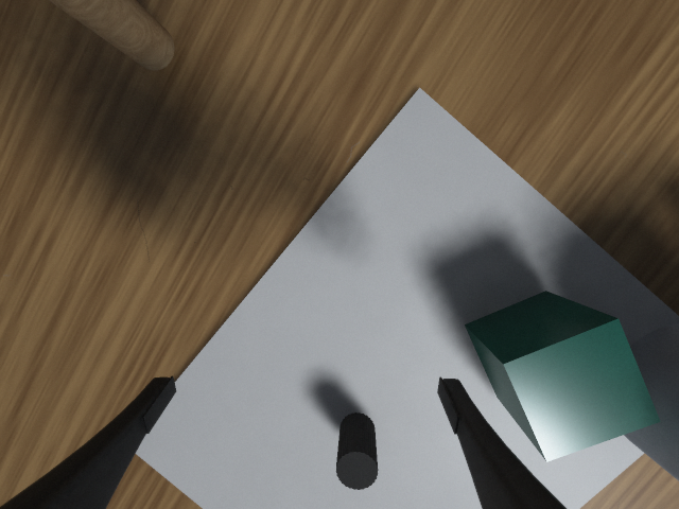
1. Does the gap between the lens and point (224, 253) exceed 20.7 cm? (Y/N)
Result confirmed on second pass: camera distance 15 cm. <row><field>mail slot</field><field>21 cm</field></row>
N
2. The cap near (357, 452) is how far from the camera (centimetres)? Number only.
12.7
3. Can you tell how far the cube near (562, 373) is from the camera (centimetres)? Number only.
10.4
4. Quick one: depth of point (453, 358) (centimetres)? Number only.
14.6
